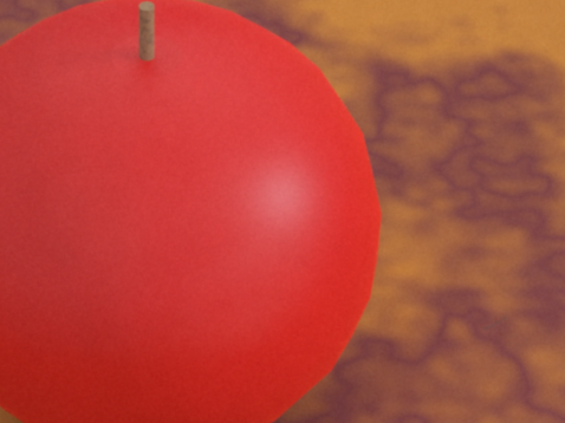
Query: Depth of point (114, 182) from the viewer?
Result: 362 mm
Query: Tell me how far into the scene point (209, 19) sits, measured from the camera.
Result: 388 mm
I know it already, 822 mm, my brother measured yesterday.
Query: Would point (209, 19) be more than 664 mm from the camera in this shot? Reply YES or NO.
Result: YES
